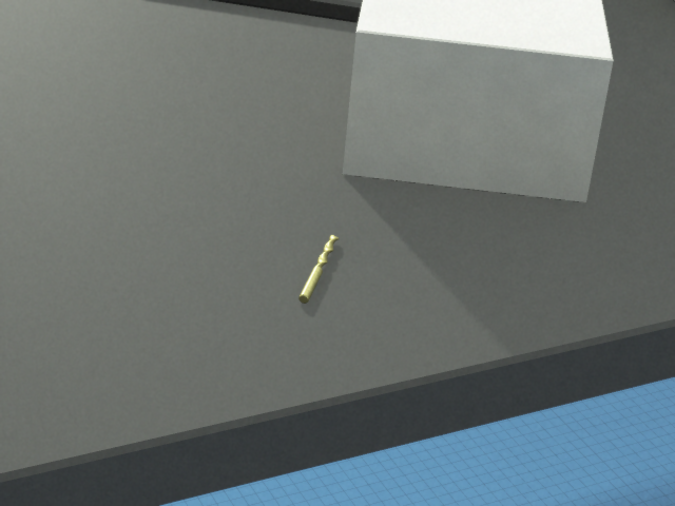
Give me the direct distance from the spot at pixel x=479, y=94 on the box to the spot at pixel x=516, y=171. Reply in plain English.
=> The distance from the spot at pixel x=479, y=94 on the box to the spot at pixel x=516, y=171 is 41 millimetres.
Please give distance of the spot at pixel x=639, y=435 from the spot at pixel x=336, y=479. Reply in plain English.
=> Measured in 3D, the distance from the spot at pixel x=639, y=435 to the spot at pixel x=336, y=479 is 457 millimetres.
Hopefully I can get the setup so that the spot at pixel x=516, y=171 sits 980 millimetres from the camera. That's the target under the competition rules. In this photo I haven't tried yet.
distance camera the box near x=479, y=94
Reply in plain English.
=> The camera sees the box near x=479, y=94 at a depth of 654 millimetres.
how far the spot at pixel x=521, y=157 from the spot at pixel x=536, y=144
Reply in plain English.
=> A string stretched from the spot at pixel x=521, y=157 to the spot at pixel x=536, y=144 would measure 9 millimetres.
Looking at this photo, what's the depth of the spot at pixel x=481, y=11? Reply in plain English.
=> The distance from the camera to the spot at pixel x=481, y=11 is 677 millimetres.
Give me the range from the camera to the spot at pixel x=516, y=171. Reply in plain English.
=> The camera sees the spot at pixel x=516, y=171 at a depth of 671 millimetres.
